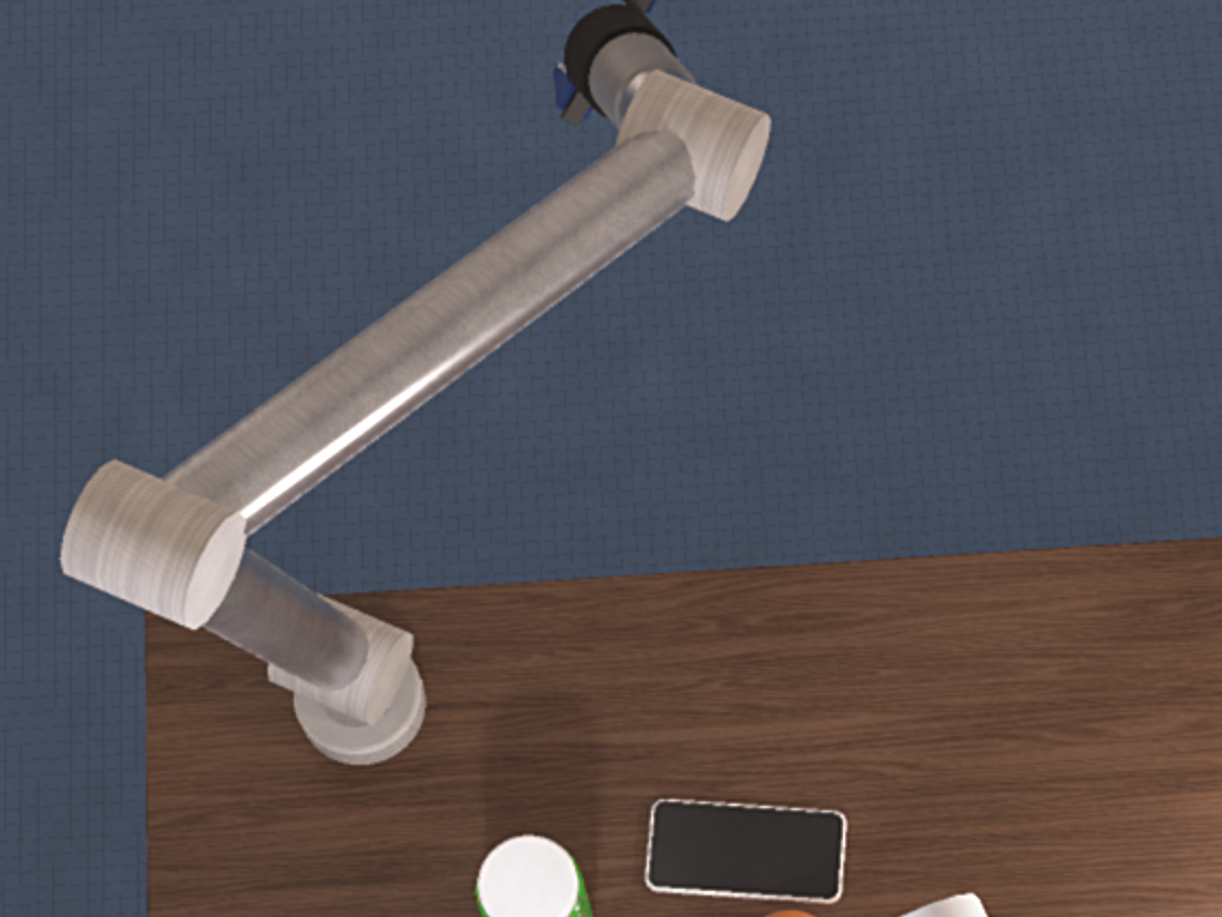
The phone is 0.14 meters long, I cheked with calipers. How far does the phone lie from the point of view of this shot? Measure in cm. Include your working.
True size: about 14.0 cm (your figure)
Opposite edges: (650, 844), (841, 858)
Size in the image = sqrt((841 - 650)^2 + (858 - 844)^2) = 192 px
Focal length: about 3160 px
Distance from the camera = focal length * true size / size in the image = 3160 * 14.0 / 192 = 230.4 cm
